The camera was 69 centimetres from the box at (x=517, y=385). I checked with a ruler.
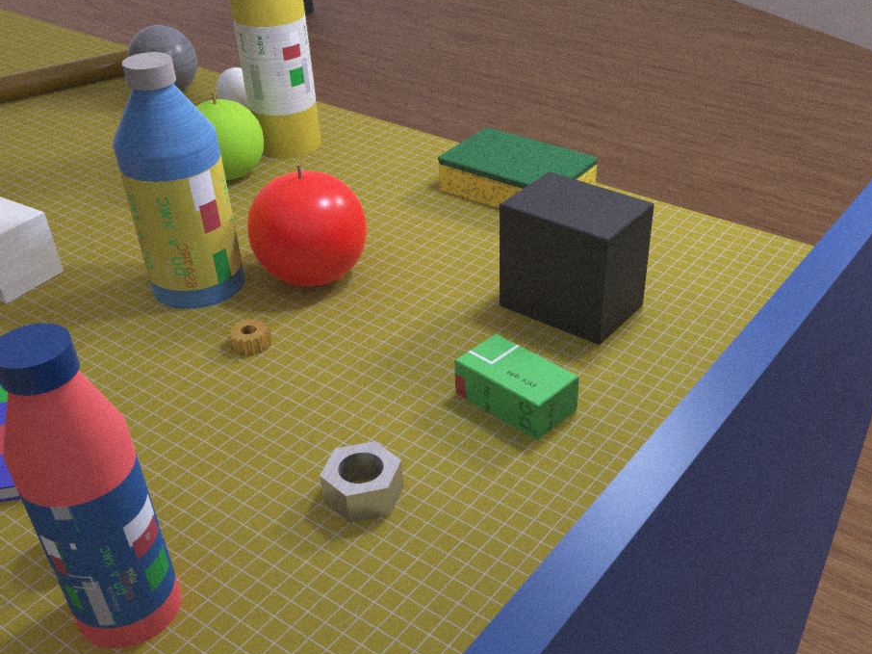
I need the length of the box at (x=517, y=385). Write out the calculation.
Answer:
Depth ≈ 69.0 cm (as stated)
Edge pixels: (463, 354), (569, 414)
Apparent span = √((569 − 463)² + (414 − 354)²) = 122 px
Focal length ≈ 960 px
True span = depth × apparent span / focal length = 69.0 × 122 / 960 = 8.8 cm
